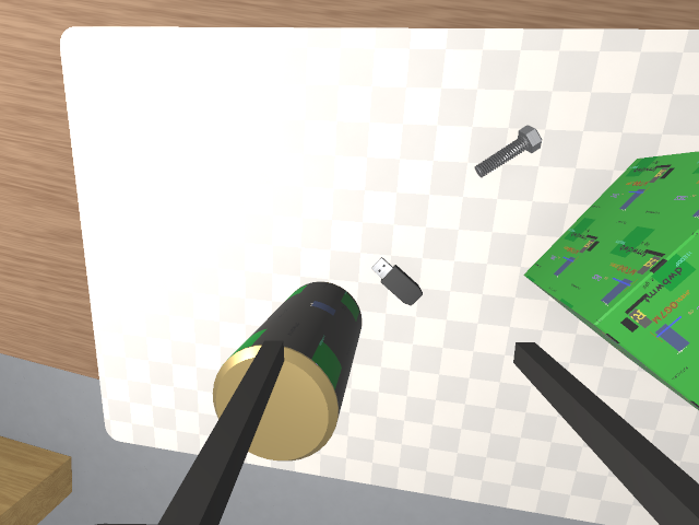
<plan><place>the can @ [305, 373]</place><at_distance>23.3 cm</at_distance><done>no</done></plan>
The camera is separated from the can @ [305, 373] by 15.9 cm.
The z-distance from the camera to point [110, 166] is 28.2 cm.
